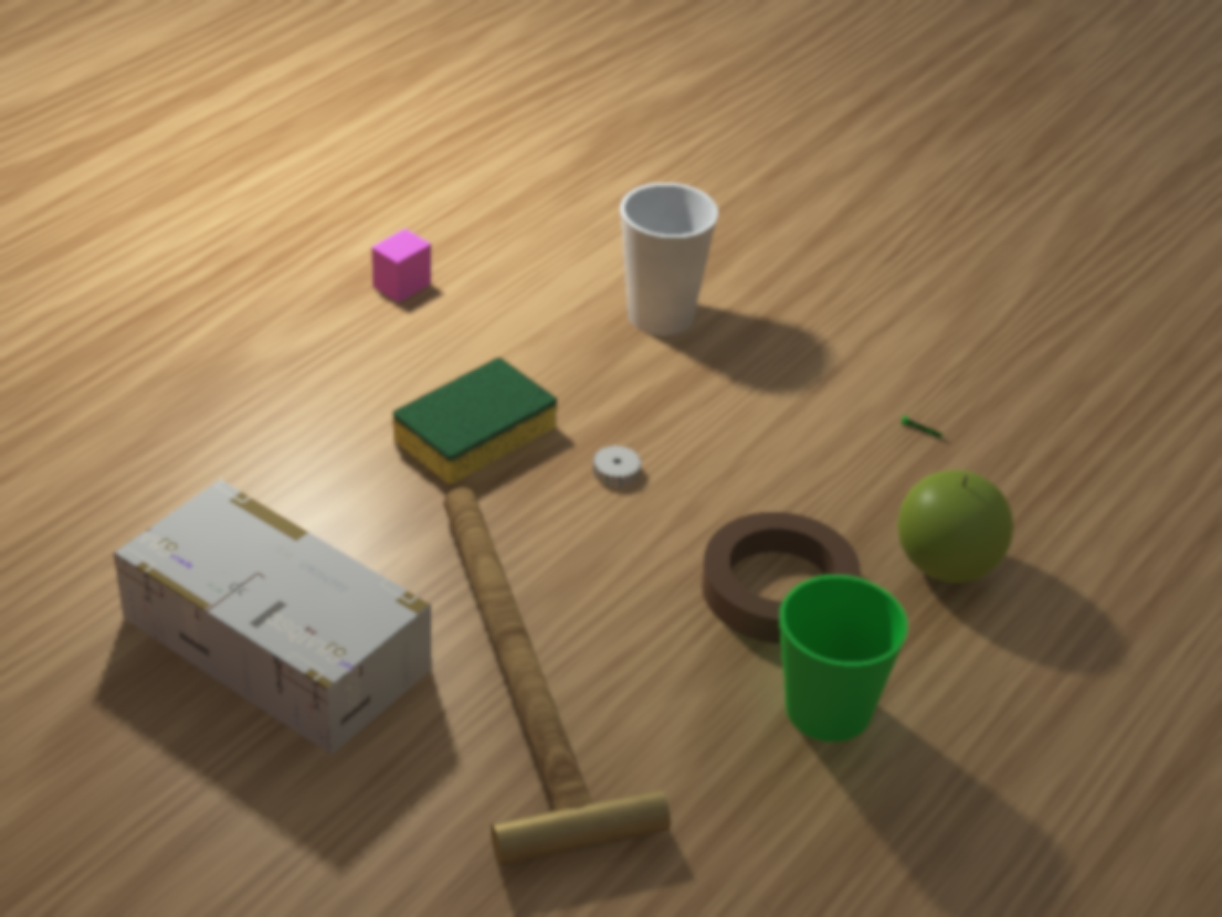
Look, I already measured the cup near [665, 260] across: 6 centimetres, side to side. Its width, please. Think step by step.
Physical span = 6.0 cm (given)
There's nothing to calculate: the width is 6.0 cm.
